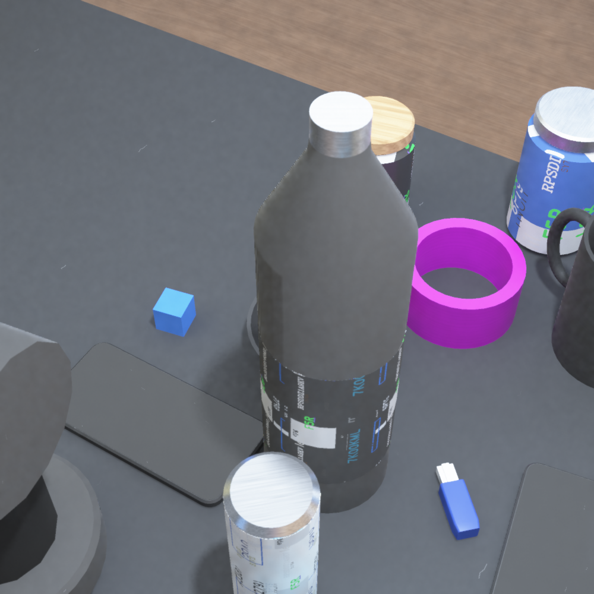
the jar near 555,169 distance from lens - 0.752 m.
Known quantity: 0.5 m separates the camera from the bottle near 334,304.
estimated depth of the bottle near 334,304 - 0.5 m.
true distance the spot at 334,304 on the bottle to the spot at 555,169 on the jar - 0.327 m.
